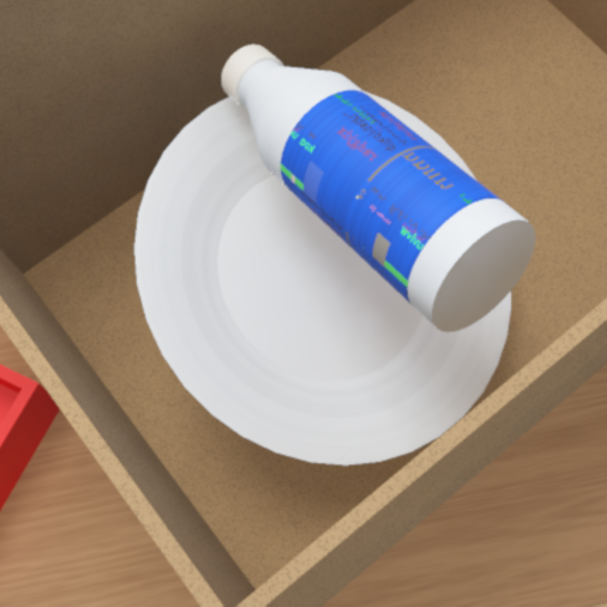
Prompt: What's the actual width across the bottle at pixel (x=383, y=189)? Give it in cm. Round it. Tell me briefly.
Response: In reality, the bottle at pixel (x=383, y=189) is 5 centimetres wide.

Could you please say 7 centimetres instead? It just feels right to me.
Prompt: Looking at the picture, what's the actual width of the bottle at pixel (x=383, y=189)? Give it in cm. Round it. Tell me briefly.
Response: The bottle at pixel (x=383, y=189) measures 5 centimetres across.

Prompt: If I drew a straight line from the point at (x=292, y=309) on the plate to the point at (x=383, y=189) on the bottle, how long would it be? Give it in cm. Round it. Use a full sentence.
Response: Between the point at (x=292, y=309) on the plate and the point at (x=383, y=189) on the bottle, the distance is 12 centimetres.

